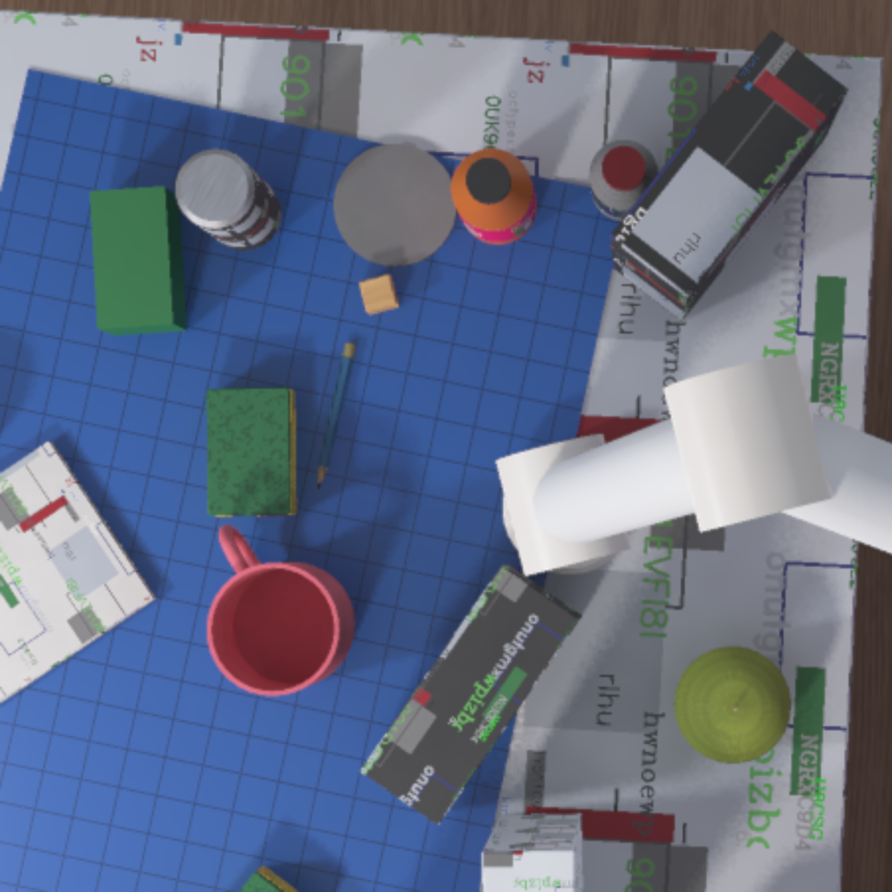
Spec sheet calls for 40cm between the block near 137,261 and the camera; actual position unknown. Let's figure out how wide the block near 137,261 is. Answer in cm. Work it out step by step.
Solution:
Depth: about 174.2 cm
Edges: (93, 263), (182, 258)
Size in pixels = sqrt((182 - 93)^2 + (263 - 258)^2) = 89 px
Focal length: about 2490 px
Physical size = depth * size in pixels / focal length = 174.2 * 89 / 2490 = 6.2 cm
